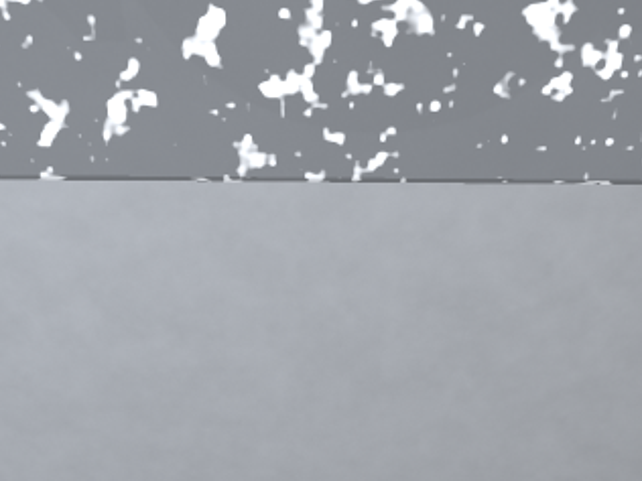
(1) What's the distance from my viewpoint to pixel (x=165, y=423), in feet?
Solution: 4.4 ft
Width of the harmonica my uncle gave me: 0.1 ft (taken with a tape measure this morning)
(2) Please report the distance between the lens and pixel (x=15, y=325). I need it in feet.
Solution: 4 ft
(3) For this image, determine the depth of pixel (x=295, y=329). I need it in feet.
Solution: 4.1 ft
